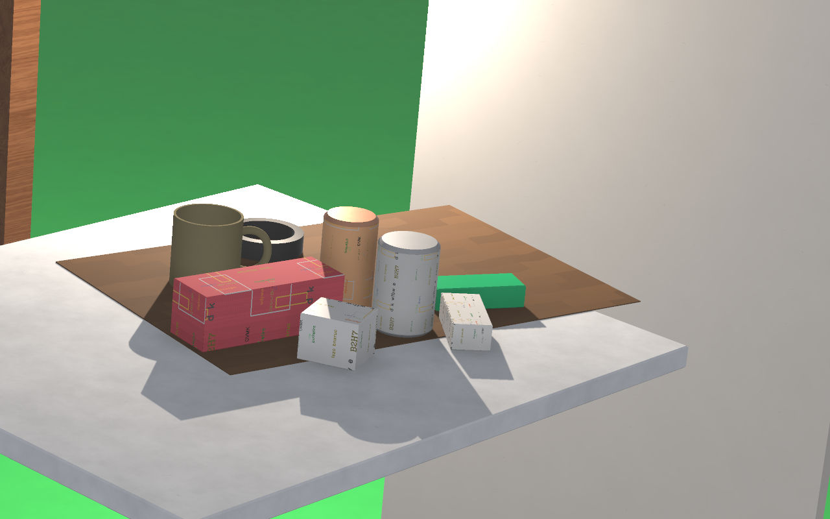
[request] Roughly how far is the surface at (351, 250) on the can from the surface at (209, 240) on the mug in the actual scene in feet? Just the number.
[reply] 0.6
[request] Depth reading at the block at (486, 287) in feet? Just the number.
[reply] 10.8
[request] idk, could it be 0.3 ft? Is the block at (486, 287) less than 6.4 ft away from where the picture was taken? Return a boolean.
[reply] False
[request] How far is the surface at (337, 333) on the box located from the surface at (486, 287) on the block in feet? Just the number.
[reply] 1
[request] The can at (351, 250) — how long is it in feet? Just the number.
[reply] 0.4
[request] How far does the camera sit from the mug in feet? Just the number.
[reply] 10.7
